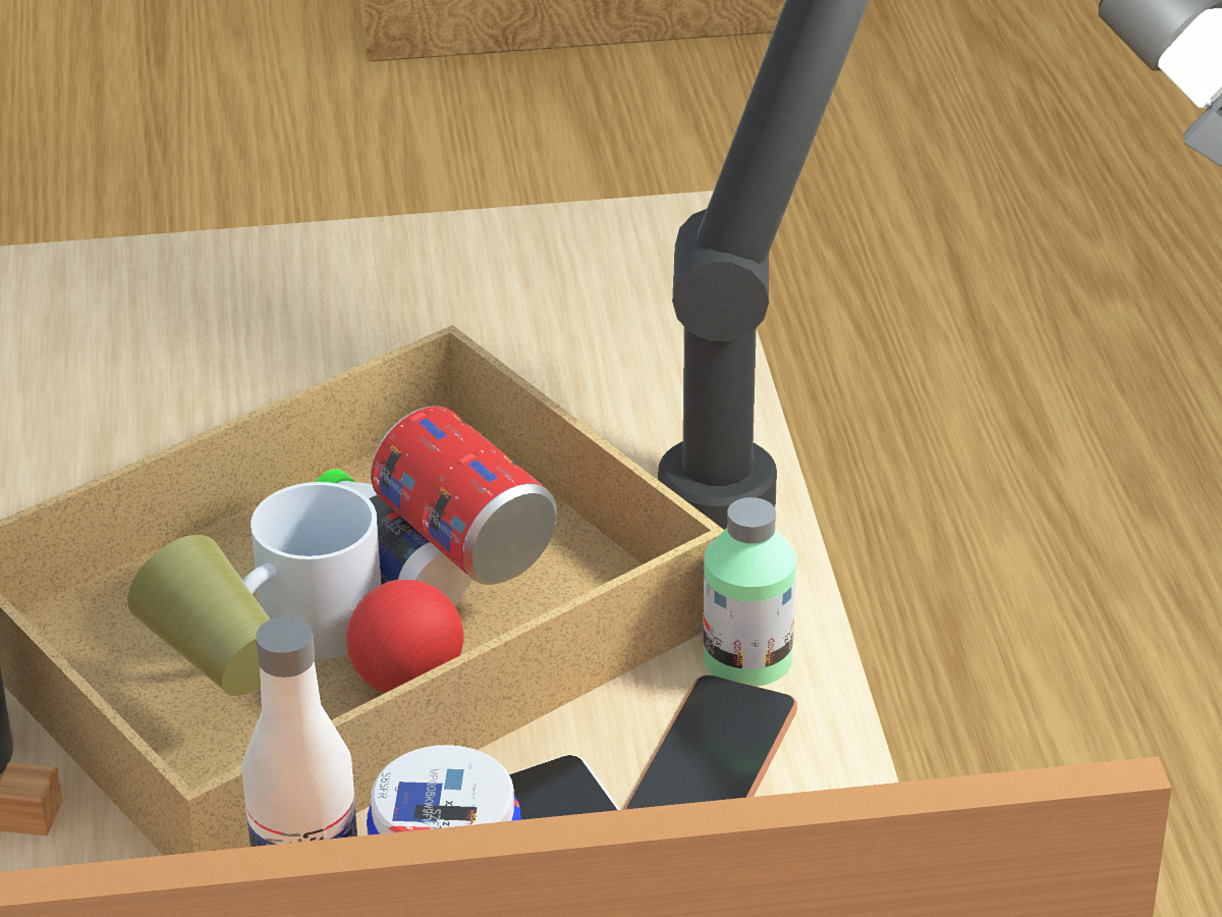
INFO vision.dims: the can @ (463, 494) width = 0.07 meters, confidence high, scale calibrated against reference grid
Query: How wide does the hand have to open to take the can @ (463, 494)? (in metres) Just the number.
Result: 0.07
